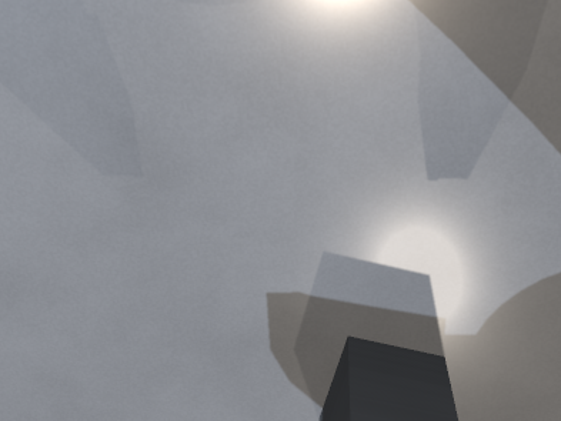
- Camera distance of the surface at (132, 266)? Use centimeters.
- 16.6 centimeters
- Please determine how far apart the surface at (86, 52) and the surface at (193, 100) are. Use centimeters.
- 2.3 centimeters
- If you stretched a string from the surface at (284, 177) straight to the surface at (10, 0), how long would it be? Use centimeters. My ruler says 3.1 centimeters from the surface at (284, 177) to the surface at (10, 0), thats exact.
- 3.1 centimeters
